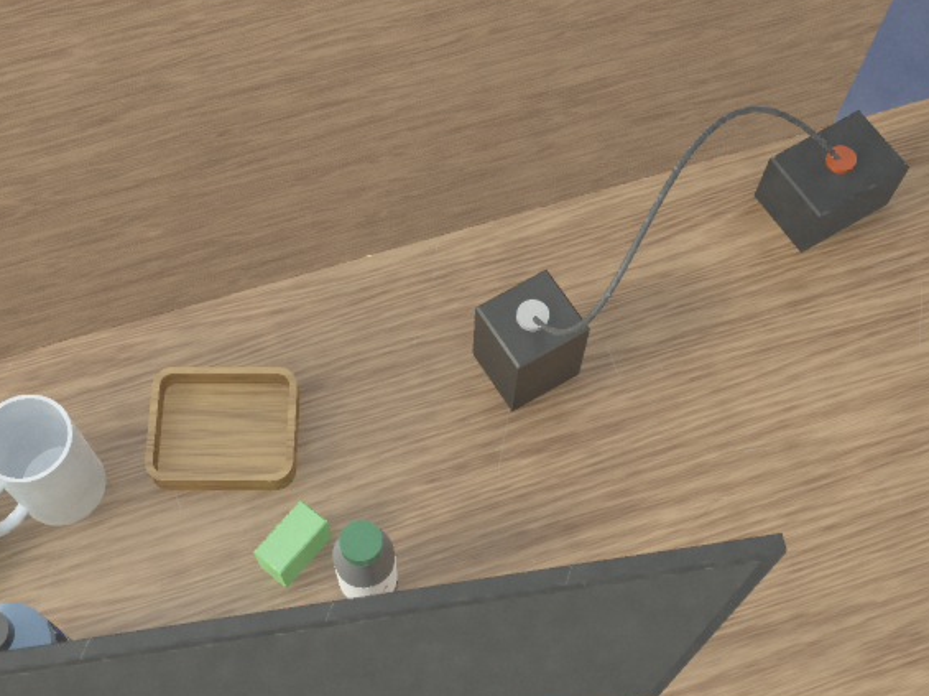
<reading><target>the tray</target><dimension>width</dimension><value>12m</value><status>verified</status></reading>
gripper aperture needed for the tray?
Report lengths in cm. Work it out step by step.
12m can't be right, so I'll go by the picture.
Depth ≈ 97.9 cm
Edges: (148, 428), (296, 428)
Size in pixels = 296 - 148 = 148 px
Focal length ≈ 1240 px
Real size = depth * size in pixels / focal length = 97.9 * 148 / 1240 = 11.7 cm
